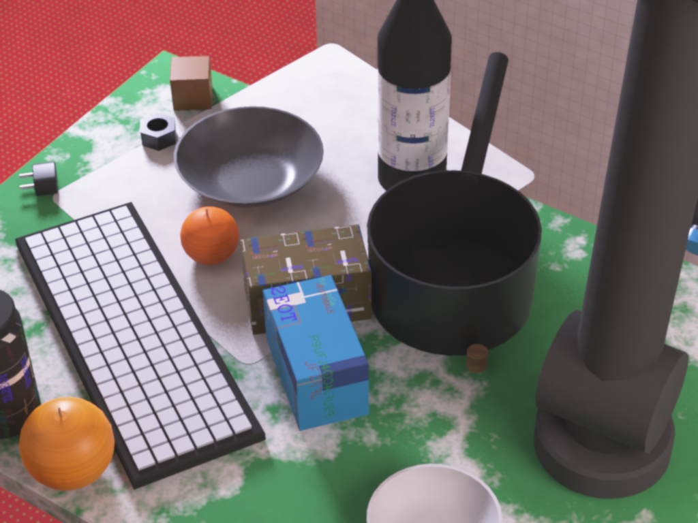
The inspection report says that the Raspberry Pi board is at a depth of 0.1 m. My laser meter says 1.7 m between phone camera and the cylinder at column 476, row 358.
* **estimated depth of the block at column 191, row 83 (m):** 2
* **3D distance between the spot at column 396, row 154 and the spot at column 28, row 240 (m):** 0.5
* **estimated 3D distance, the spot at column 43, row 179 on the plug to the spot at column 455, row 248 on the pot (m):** 0.5
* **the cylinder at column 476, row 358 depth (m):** 1.7
